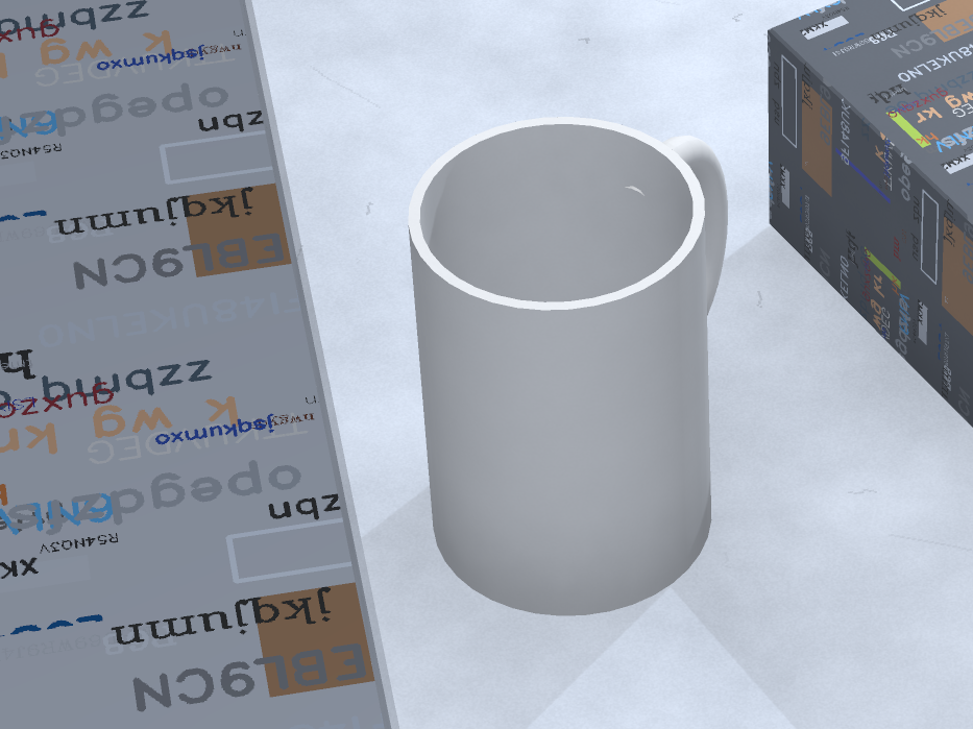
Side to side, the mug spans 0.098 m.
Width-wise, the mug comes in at 0.098 m.
